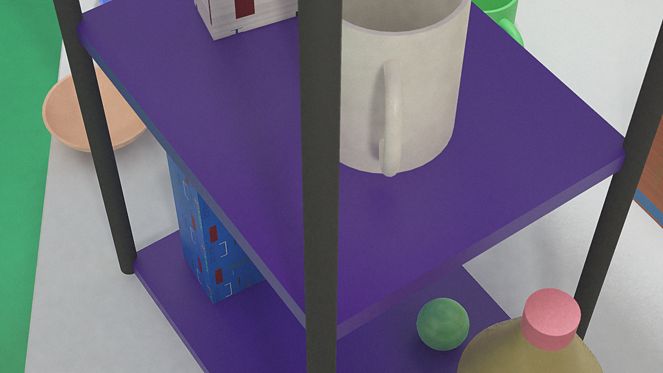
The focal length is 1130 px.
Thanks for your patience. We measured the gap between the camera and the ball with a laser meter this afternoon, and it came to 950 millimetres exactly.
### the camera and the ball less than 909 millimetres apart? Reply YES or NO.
NO

